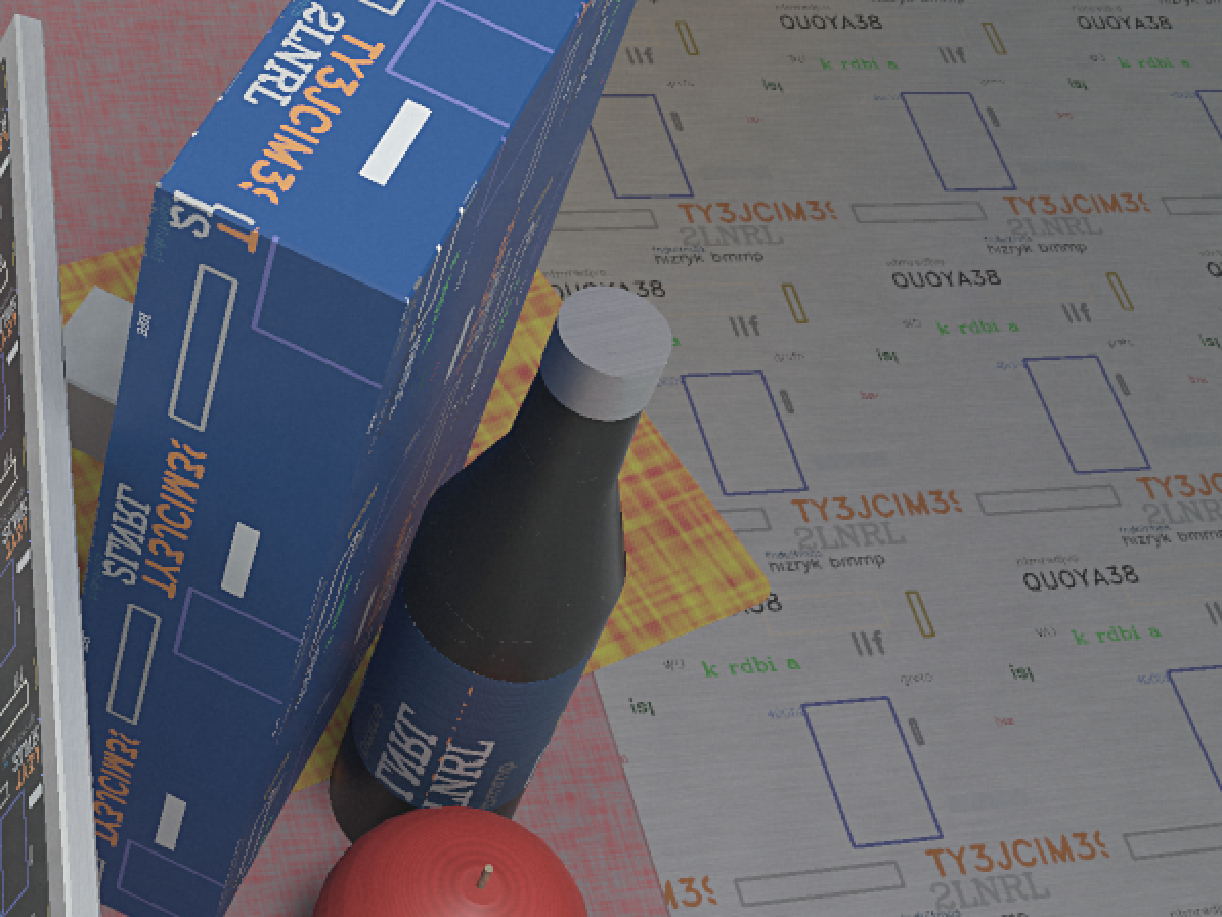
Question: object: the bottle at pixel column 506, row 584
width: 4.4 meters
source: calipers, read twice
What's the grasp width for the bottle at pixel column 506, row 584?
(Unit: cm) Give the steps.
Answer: 4.4 meters can't be right, so I'll go by the picture.
Distance from the camera ~ 68.6 cm
Endpoints: (413, 538), (611, 611)
Span in pixels = sqrt((611 - 413)**2 + (611 - 538)**2) = 211 px
Focal length ~ 2480 px
Physical span = distance from the camera * span in pixels / focal length = 68.6 * 211 / 2480 = 5.8 cm
